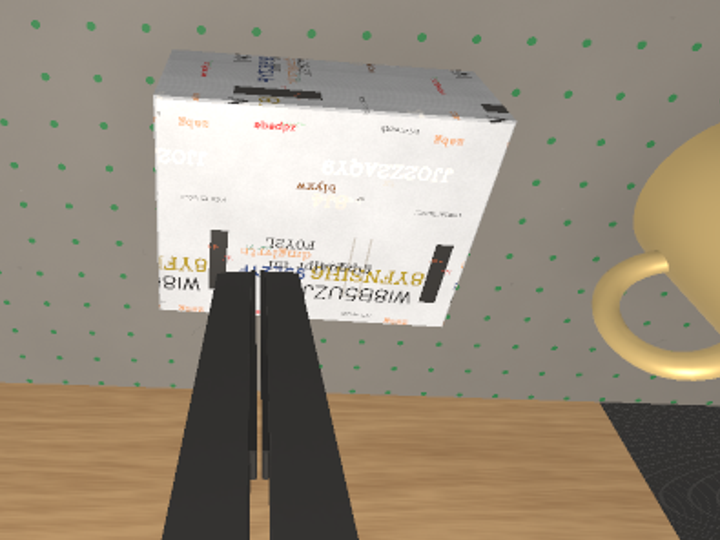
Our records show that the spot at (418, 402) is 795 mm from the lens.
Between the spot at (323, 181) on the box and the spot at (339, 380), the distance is 167 mm.
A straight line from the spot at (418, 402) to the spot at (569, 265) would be 535 mm long.
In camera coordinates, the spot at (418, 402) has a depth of 795 mm.
